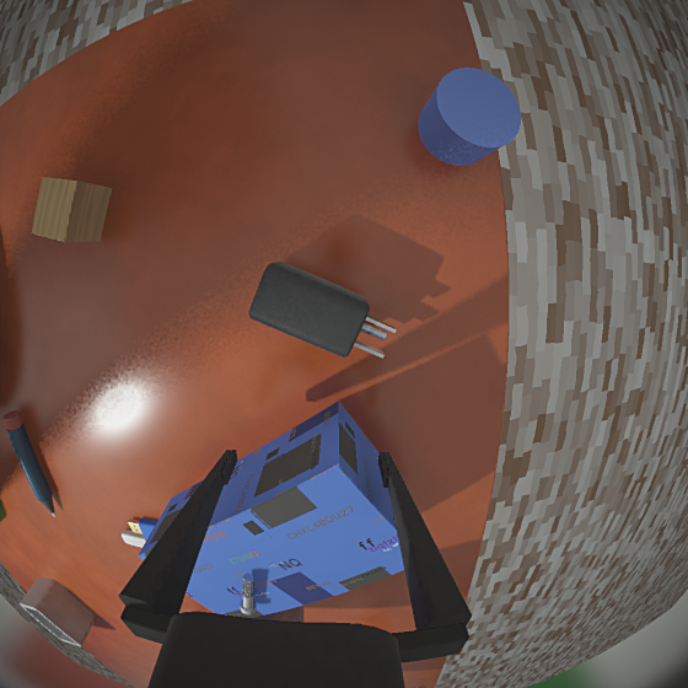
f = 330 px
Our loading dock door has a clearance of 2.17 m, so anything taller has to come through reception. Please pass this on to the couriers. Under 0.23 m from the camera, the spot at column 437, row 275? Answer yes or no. yes
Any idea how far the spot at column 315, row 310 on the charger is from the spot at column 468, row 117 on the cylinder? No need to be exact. approximately 0.11 m
